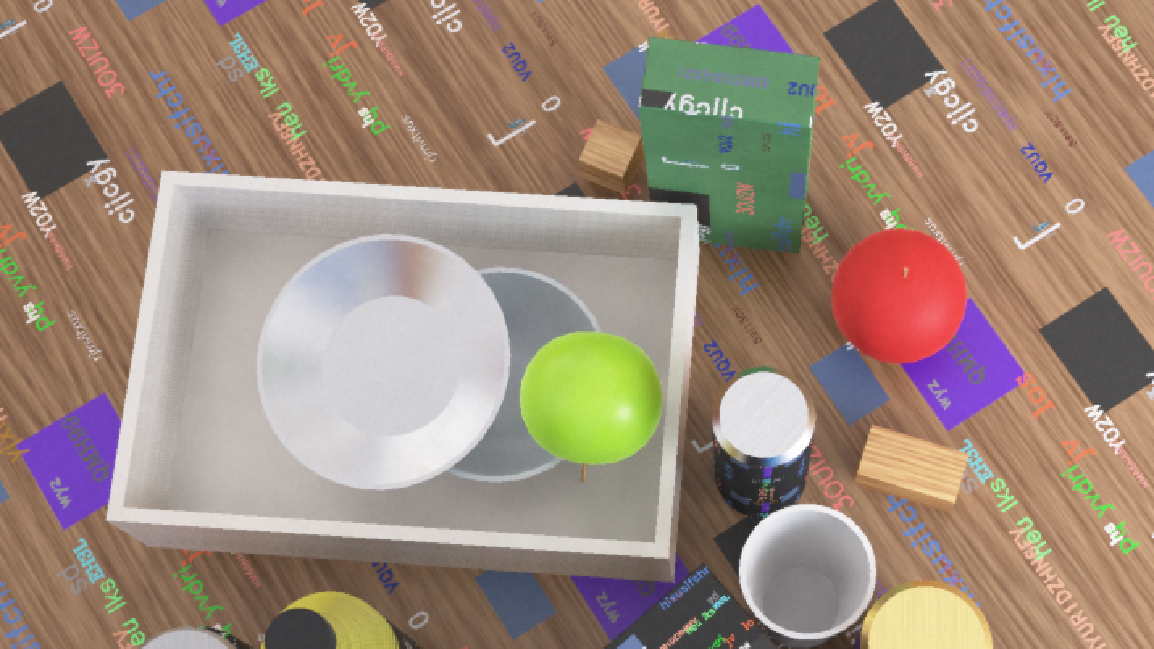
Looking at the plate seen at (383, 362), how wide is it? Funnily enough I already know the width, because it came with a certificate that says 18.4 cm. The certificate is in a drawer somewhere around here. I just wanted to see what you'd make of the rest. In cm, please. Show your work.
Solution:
Physical size = 18.4 cm (given)
So the width is 18.4 cm.
